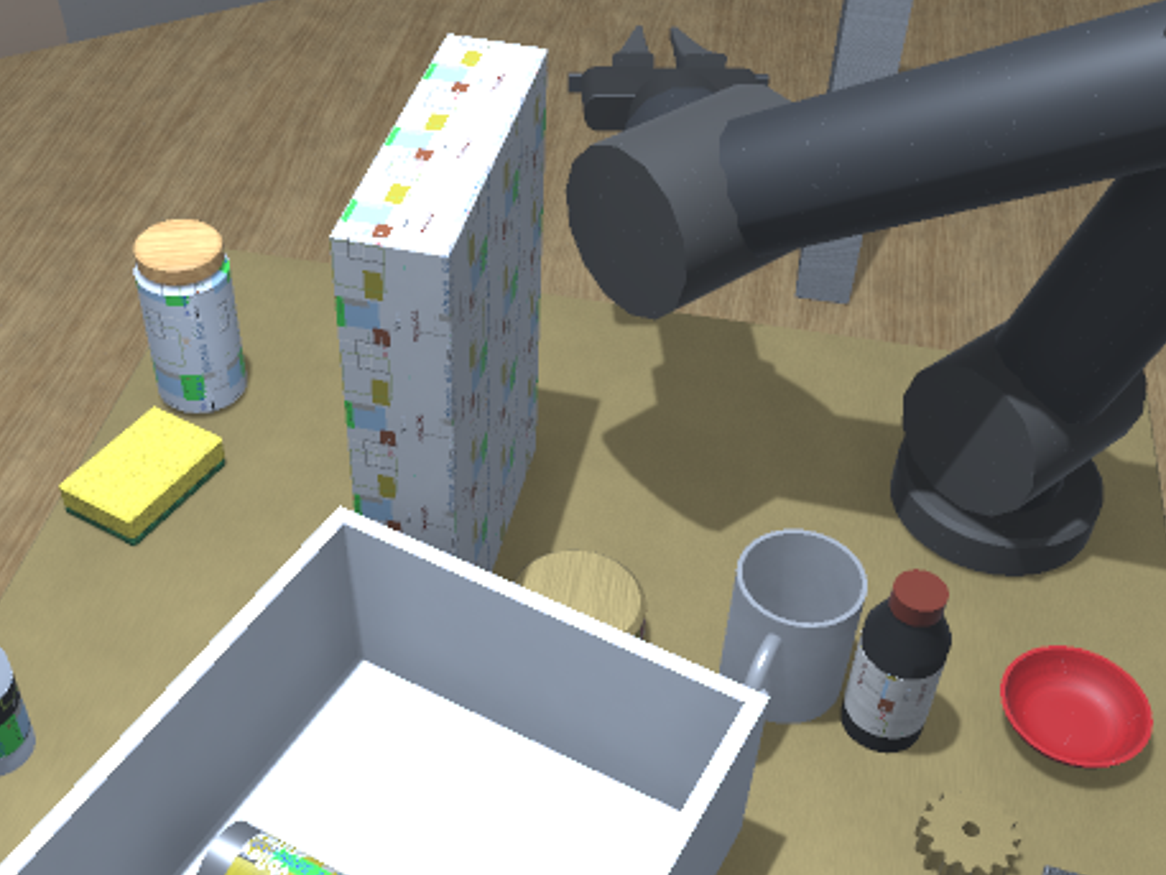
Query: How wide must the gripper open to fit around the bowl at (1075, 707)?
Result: 8.6 cm
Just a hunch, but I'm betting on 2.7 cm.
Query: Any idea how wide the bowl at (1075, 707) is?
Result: 8.6 cm
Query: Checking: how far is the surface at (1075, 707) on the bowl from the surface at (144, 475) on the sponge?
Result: 60.1 cm
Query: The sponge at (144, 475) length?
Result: 9.6 cm
